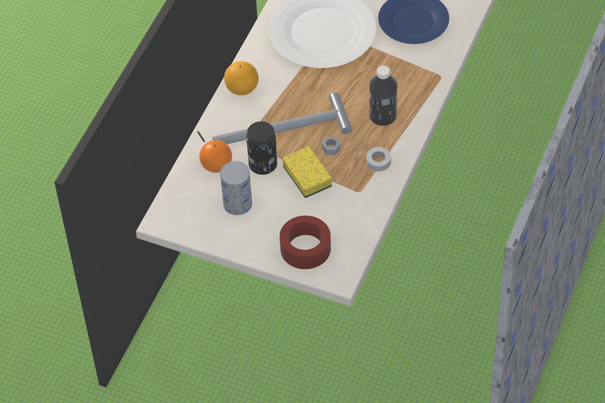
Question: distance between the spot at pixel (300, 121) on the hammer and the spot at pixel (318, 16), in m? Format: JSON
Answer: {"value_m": 0.36}

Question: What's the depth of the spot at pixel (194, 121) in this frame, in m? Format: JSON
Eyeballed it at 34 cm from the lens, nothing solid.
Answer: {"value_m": 4.84}

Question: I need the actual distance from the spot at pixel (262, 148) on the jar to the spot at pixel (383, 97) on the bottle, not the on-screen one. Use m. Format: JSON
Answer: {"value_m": 0.31}

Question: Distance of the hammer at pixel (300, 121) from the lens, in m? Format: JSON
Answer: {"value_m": 4.31}

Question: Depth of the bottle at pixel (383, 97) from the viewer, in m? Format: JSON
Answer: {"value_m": 4.25}

